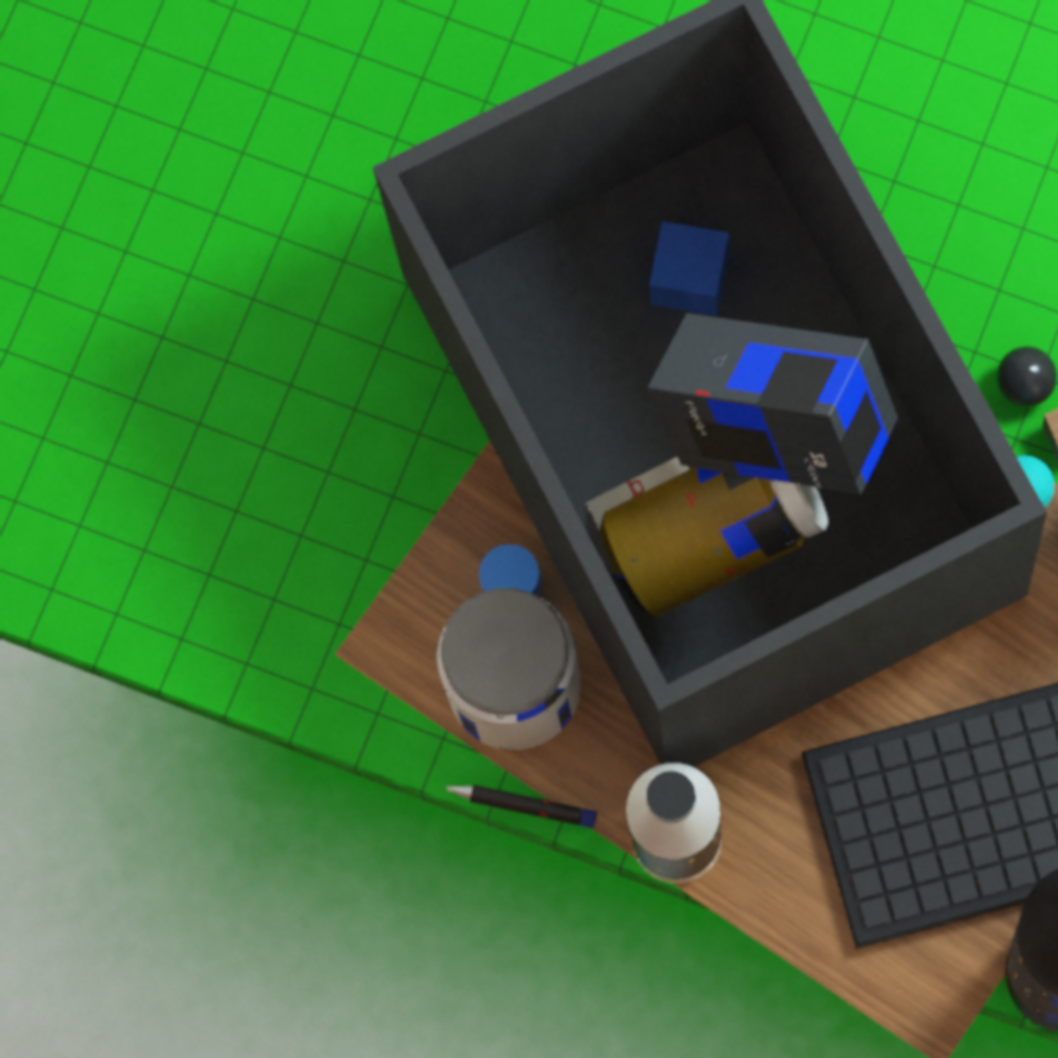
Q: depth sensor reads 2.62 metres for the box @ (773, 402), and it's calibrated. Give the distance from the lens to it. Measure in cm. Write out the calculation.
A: Distance from the camera ~ 262.0 cm (from the question)
Answer: 262.0 cm
